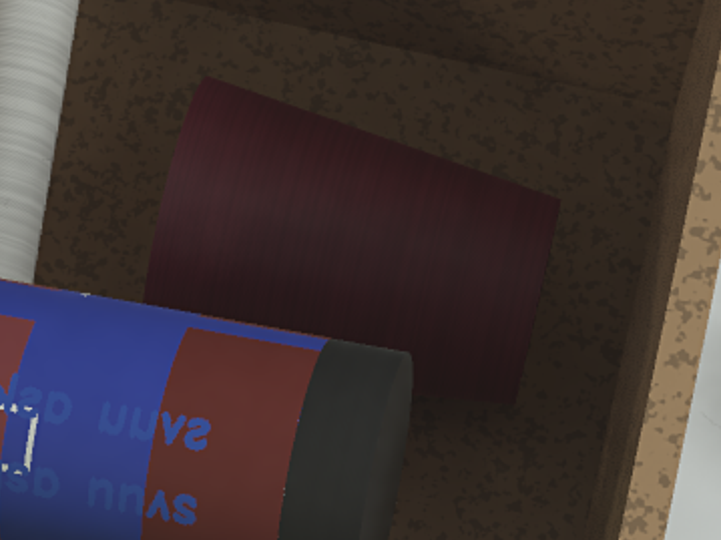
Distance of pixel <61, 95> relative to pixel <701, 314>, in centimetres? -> I get 22.8 centimetres.
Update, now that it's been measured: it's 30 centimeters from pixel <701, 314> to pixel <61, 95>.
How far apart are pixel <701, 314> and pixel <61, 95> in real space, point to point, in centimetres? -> It's 30 centimetres, as stated.
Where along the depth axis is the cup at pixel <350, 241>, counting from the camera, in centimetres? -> The camera is 95.8 centimetres from the cup at pixel <350, 241>.
